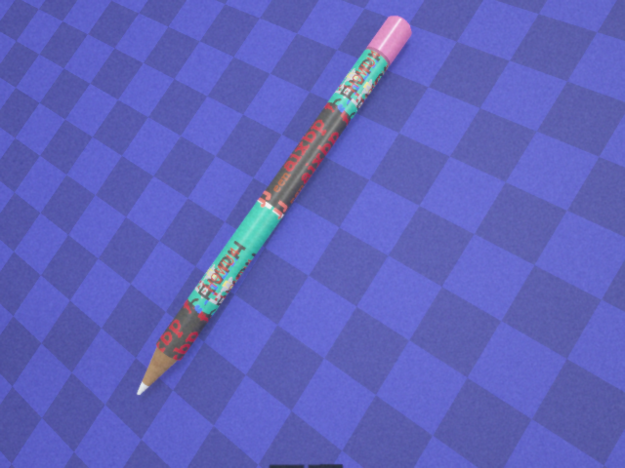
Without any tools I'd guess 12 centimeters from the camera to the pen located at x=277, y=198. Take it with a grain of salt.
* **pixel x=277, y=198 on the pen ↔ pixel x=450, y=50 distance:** 7 centimeters
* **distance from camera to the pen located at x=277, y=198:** 14 centimeters
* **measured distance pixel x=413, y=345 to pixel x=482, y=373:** 2 centimeters
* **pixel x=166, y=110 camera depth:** 17 centimeters
